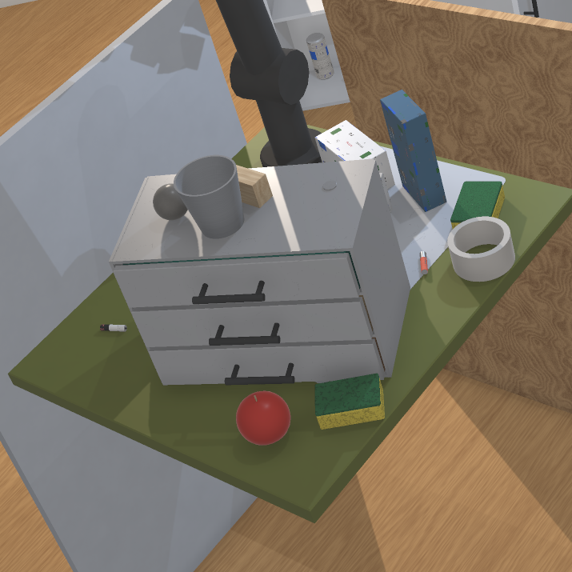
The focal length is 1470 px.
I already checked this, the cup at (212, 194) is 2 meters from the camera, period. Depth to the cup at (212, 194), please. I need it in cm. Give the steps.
Distance from the camera ≈ 200.0 cm, as given
No estimate is needed, so the answer is 200.0 cm.
